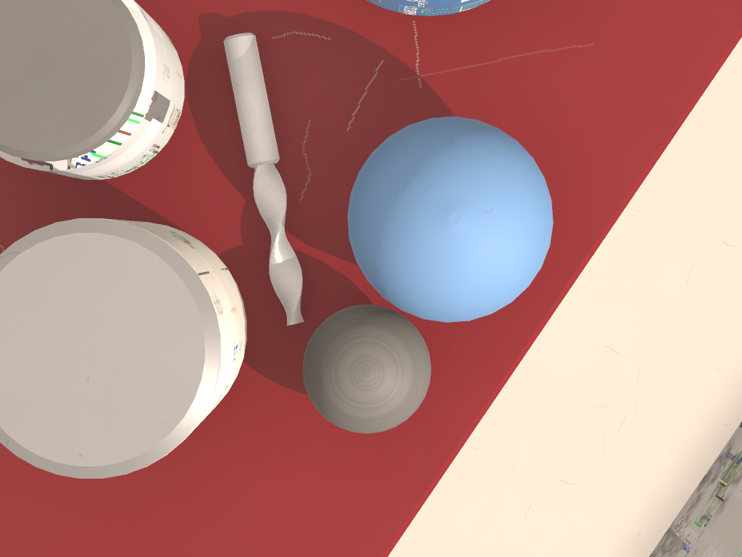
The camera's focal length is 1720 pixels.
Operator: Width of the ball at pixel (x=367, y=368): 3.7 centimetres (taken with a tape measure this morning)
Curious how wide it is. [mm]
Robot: 37 mm.
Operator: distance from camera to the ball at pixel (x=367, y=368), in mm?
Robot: Approximately 487 mm.
